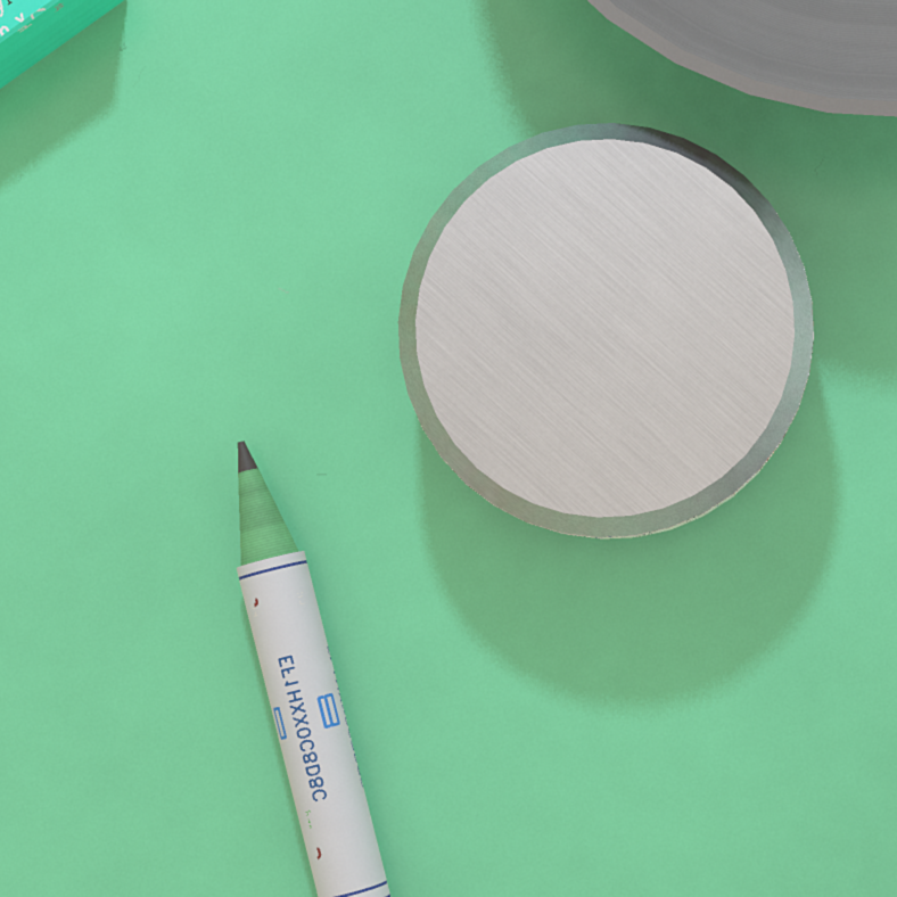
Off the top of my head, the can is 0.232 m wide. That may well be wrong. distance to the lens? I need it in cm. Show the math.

Real size ≈ 8.4 cm
Opposite edges: (421, 238), (790, 422)
Apparent size = √((790 − 421)² + (422 − 238)²) = 412 px
Focal length ≈ 2660 px
Depth = focal length × real size / apparent size = 2660 × 8.4 / 412 = 54.2 cm
